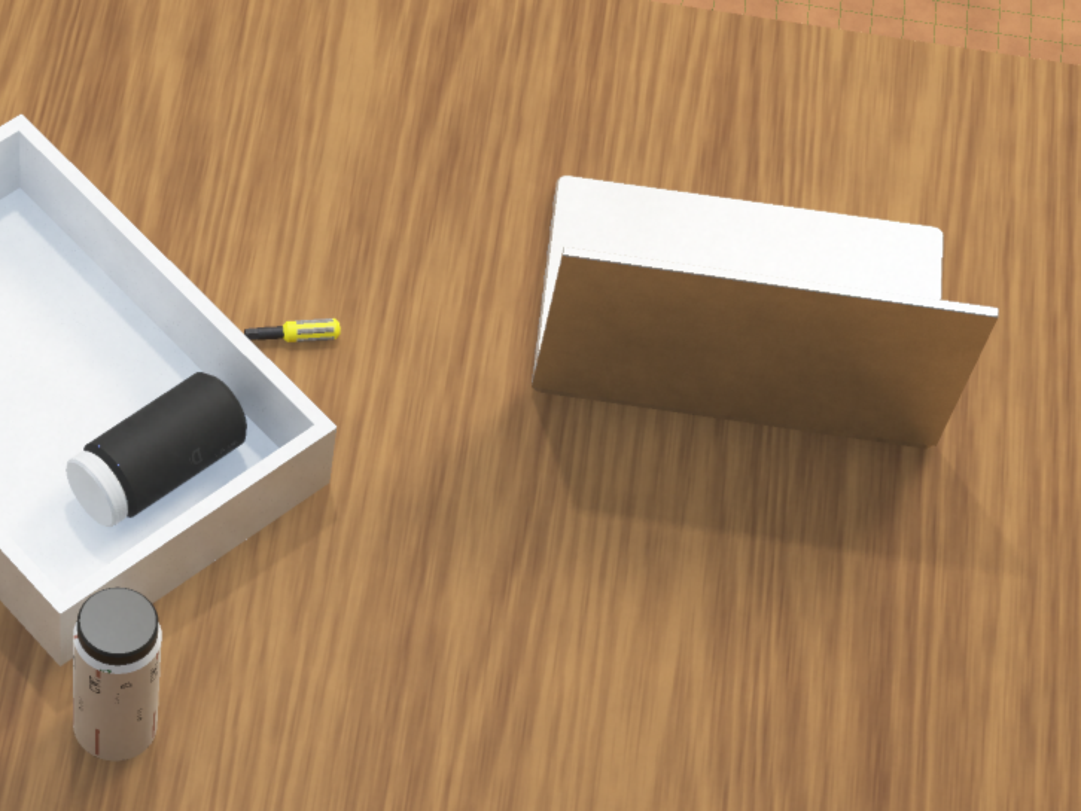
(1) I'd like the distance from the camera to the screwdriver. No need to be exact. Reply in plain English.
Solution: In camera coordinates, the screwdriver has a depth of 2.4 meters.
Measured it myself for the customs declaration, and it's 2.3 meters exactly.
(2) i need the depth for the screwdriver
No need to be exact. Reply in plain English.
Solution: The range from the camera to the screwdriver is 2.3 meters.
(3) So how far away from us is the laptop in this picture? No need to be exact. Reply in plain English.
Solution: The distance between the lens and the laptop is 2.2 meters.
